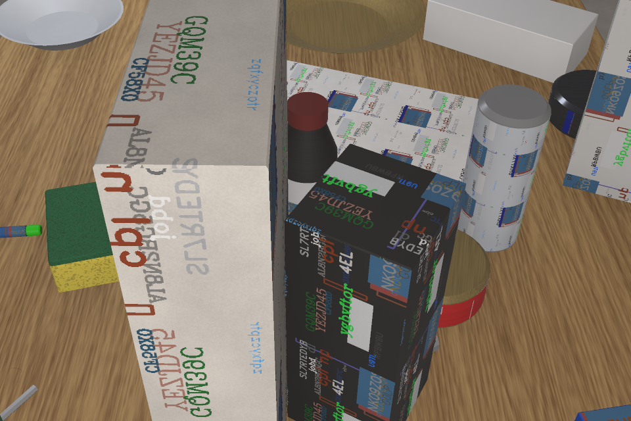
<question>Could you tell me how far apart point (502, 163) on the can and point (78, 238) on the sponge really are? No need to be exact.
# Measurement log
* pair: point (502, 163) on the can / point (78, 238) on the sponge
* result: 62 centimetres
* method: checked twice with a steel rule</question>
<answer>62 centimetres</answer>
